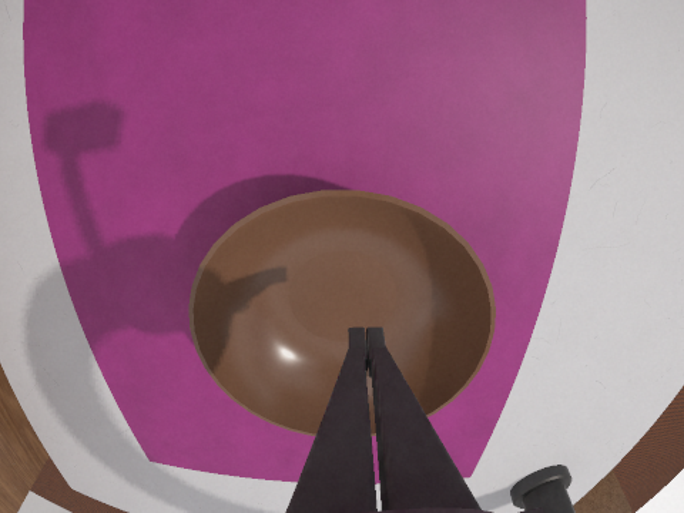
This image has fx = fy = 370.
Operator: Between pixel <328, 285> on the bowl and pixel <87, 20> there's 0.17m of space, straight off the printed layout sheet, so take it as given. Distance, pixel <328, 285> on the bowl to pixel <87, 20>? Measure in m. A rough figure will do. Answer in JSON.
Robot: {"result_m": 0.17}
